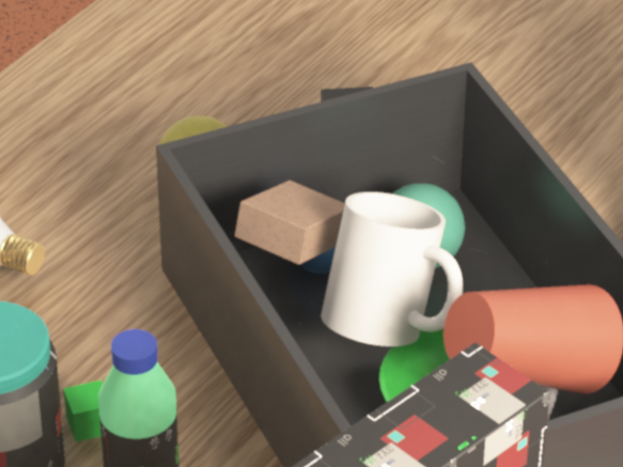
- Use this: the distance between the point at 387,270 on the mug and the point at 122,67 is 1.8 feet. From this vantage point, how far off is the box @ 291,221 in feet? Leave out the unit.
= 6.9
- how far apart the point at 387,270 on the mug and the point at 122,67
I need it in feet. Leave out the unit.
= 1.8
